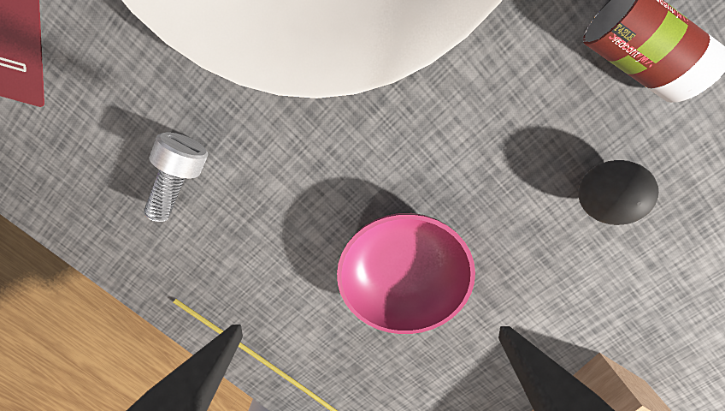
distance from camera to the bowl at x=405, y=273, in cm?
I'd estimate 25.8 centimetres.
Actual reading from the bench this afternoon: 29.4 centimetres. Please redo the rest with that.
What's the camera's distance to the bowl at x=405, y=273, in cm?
That's 29.4 centimetres.
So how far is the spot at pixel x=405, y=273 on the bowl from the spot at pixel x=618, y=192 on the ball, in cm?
Straight line: 16.1 centimetres.
